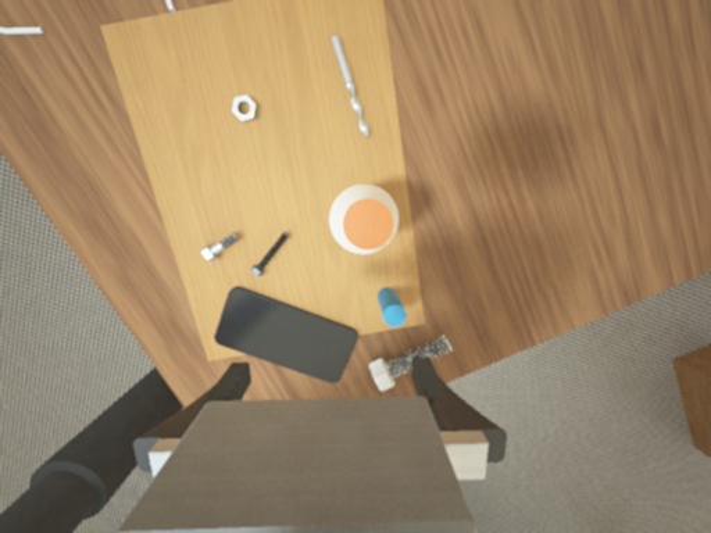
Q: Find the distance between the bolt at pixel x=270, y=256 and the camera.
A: Looks like 11.8 in.
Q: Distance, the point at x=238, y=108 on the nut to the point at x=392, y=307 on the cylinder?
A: Estimated: 9.2 in.
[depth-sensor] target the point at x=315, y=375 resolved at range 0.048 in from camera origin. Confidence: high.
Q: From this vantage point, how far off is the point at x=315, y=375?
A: I think there's been a mix-up: it looks like 13.1 in, not 0.048 in.
